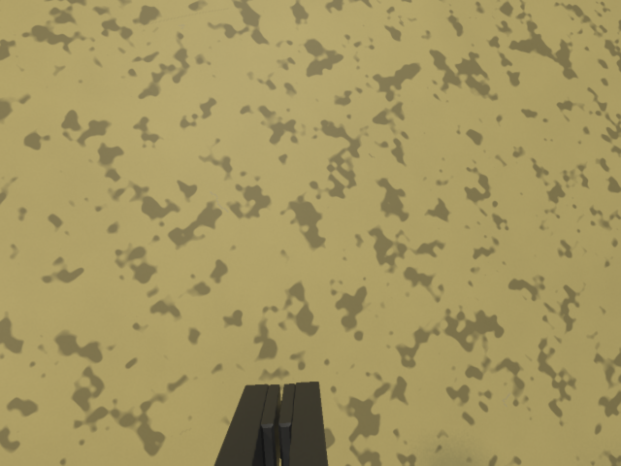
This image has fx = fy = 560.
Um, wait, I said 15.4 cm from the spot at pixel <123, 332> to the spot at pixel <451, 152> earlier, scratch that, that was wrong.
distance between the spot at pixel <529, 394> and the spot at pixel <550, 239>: 7.6 cm
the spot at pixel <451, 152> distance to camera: 27.6 cm
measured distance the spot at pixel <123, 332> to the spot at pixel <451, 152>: 17.3 cm
